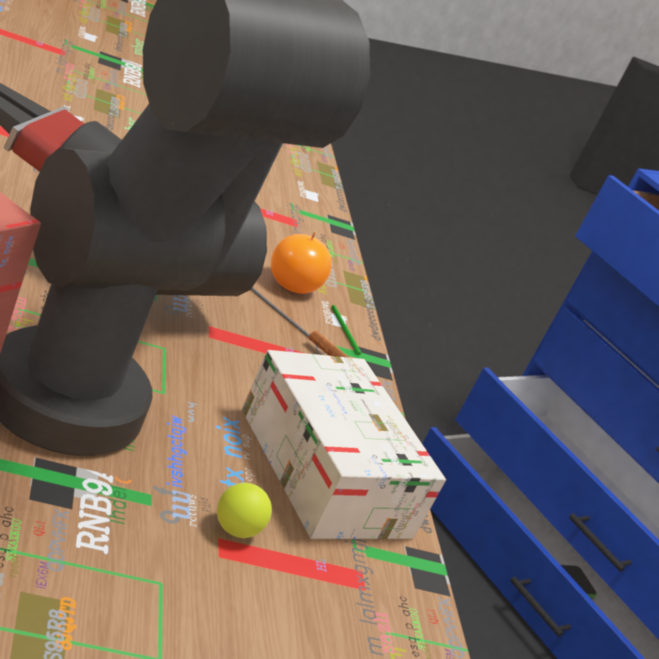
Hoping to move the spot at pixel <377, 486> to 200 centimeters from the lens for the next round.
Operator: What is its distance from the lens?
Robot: 92.4 centimeters
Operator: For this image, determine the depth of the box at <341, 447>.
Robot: 93.2 centimeters
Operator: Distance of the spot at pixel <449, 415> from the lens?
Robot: 247 centimeters
